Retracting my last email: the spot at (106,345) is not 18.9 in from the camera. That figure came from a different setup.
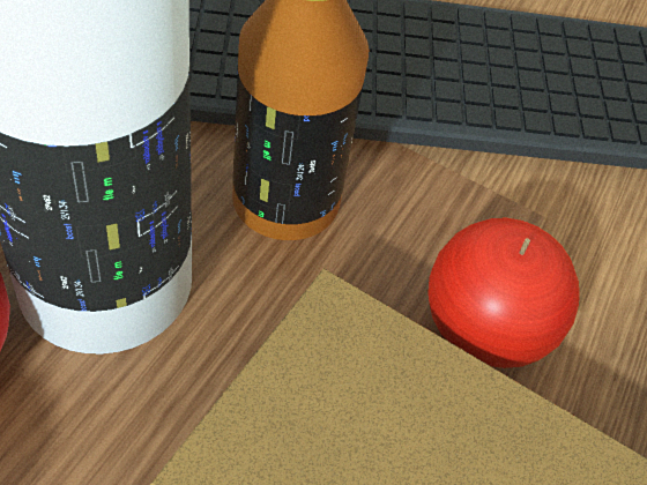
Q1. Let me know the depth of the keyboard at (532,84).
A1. 23 in.

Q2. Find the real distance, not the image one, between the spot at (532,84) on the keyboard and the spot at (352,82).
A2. 7.9 in.

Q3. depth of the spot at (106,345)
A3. 18 in.

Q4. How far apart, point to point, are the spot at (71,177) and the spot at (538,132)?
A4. 12.5 in.

